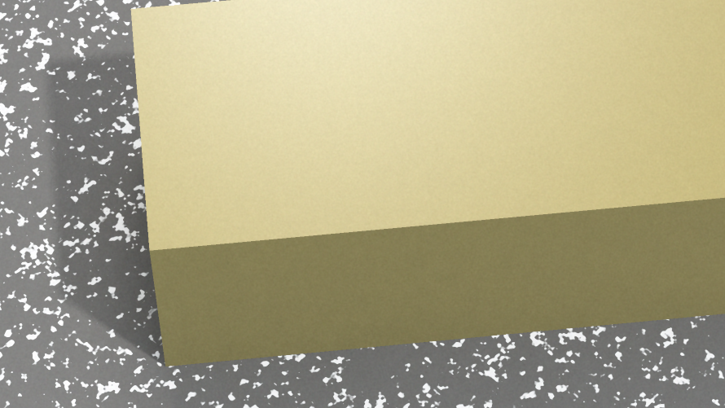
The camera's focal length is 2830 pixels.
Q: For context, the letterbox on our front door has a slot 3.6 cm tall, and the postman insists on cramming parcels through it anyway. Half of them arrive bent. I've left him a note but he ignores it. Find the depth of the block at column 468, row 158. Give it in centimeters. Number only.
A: 49.7
